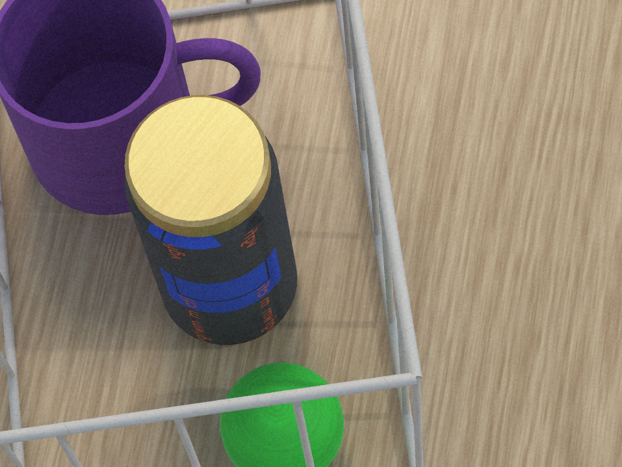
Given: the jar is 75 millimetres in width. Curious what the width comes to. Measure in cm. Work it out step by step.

True size ~ 7.5 cm (from the question)
There's nothing to calculate: the width is 7.5 cm.
